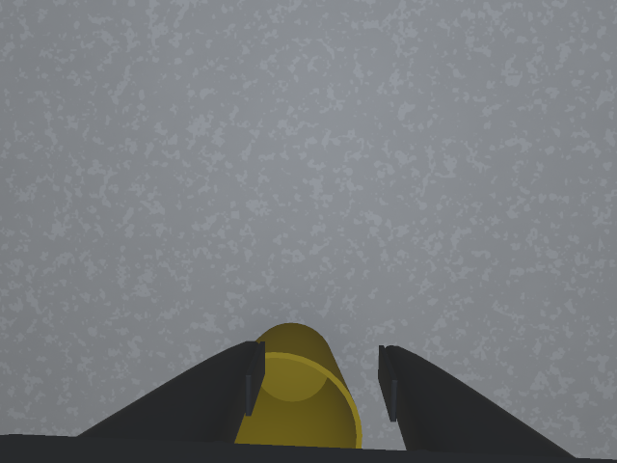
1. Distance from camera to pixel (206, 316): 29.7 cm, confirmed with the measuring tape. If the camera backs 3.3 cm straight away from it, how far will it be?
33 cm.
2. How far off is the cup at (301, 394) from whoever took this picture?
Around 29.4 cm.
